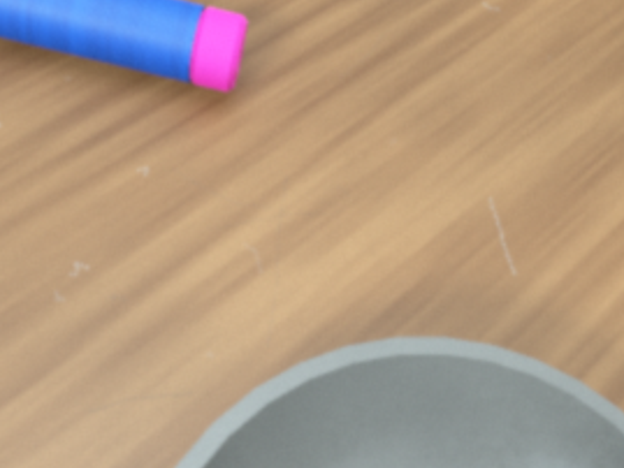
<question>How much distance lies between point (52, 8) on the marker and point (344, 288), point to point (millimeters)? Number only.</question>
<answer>75</answer>
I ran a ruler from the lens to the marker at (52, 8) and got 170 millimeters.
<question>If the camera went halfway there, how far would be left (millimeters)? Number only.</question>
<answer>85</answer>
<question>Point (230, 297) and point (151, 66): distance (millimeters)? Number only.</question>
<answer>45</answer>
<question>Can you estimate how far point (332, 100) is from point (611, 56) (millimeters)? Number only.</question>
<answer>65</answer>
